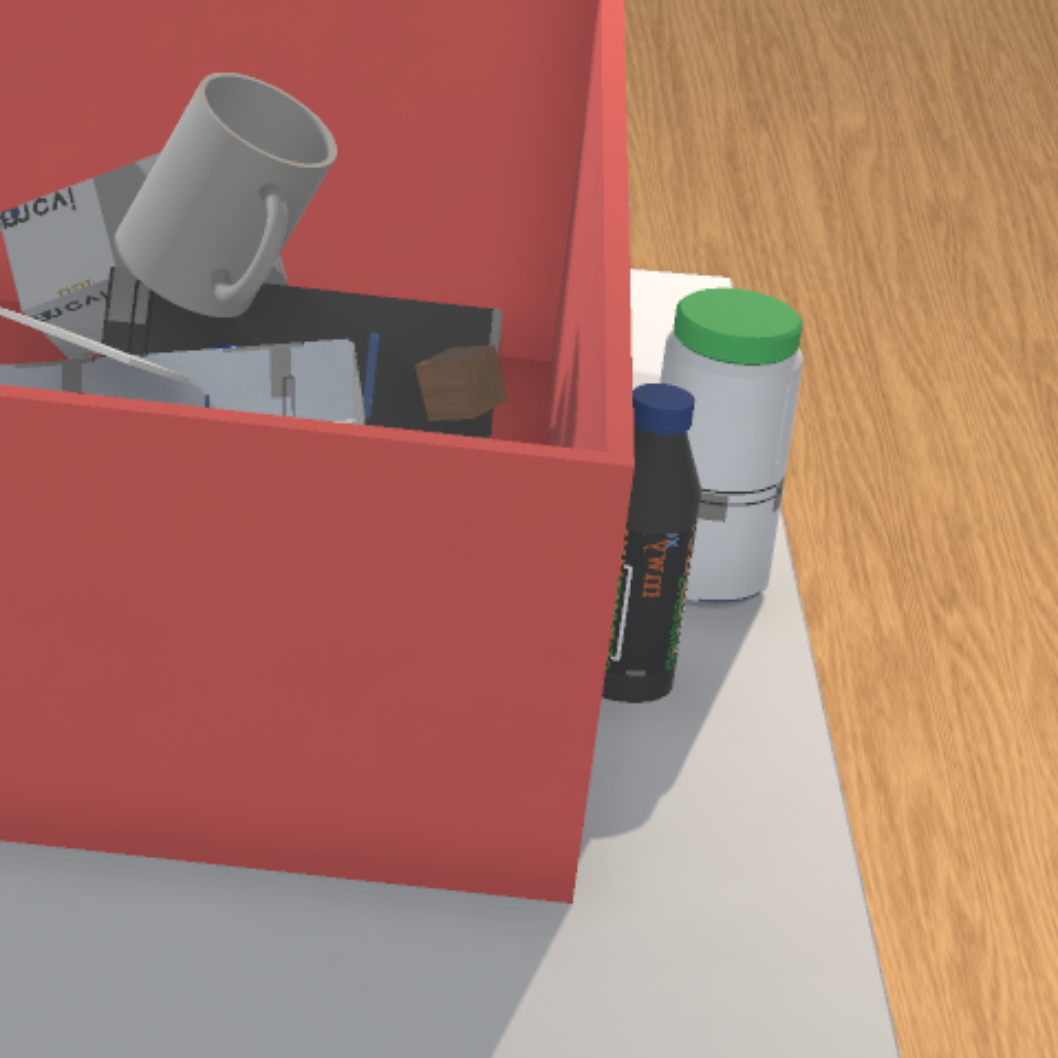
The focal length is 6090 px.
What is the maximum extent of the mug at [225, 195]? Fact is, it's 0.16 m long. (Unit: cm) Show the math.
Physical size ≈ 16.0 cm (from the question)
There's nothing to calculate: the length is 16.0 cm.
